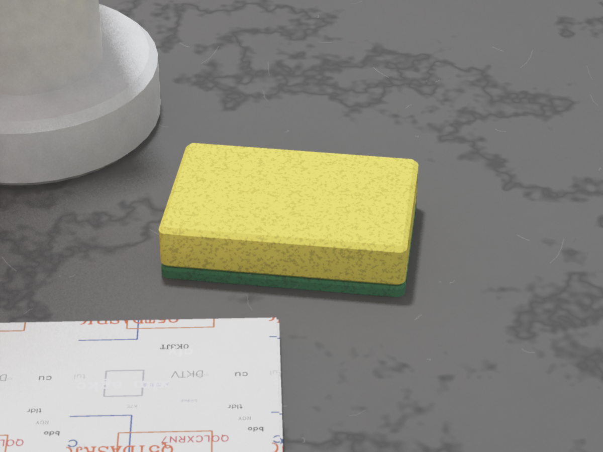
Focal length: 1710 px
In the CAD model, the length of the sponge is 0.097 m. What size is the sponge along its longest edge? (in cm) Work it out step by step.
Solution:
Actual size ≈ 9.7 cm (your figure)
So the length is 9.7 cm.
